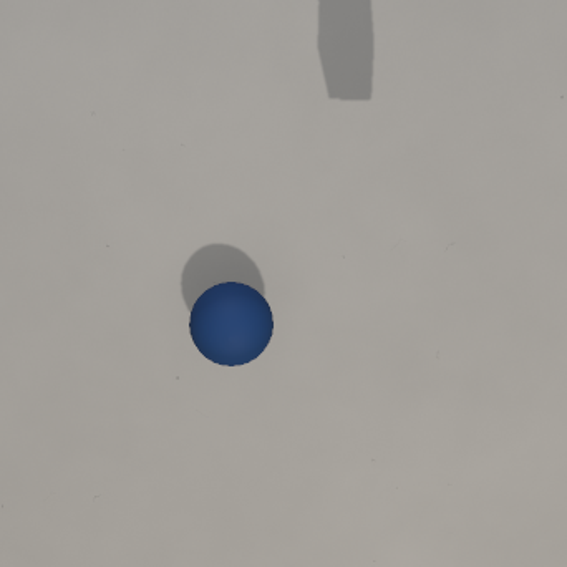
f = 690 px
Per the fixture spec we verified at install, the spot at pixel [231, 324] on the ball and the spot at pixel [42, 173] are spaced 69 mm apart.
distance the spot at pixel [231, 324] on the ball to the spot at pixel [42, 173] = 69 mm
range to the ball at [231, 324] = 183 mm
